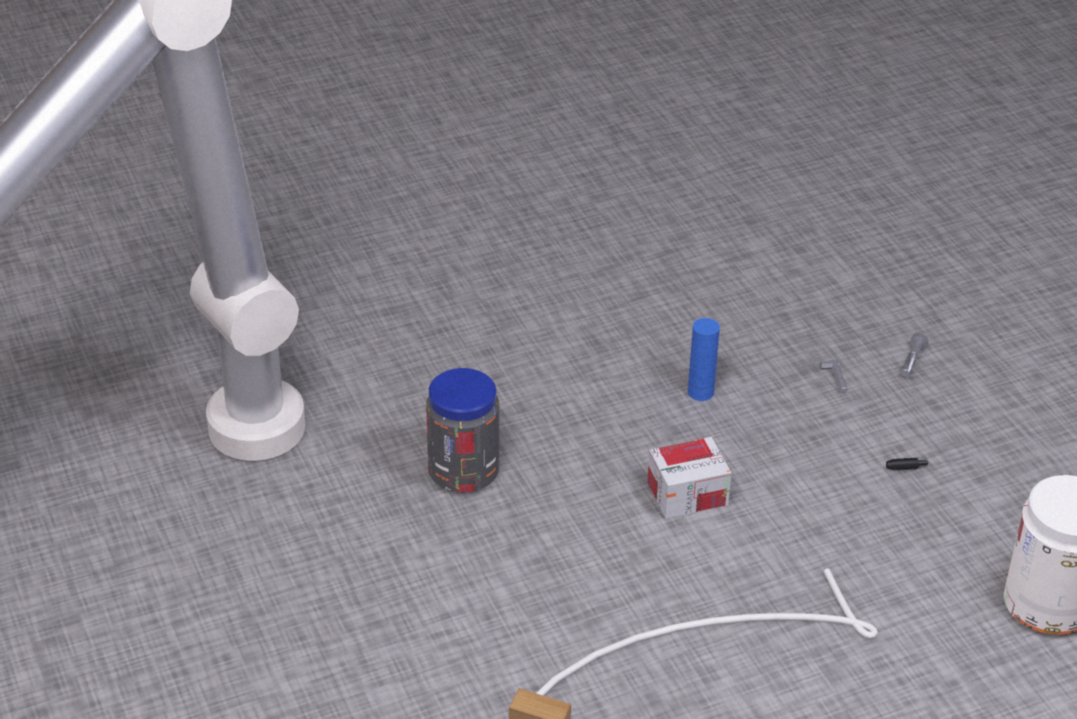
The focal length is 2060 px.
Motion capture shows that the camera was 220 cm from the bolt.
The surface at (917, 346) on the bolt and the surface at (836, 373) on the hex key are 10 cm apart.
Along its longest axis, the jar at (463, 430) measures 12 cm.
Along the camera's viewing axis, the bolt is 220 cm out.
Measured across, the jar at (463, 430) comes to 7 cm.
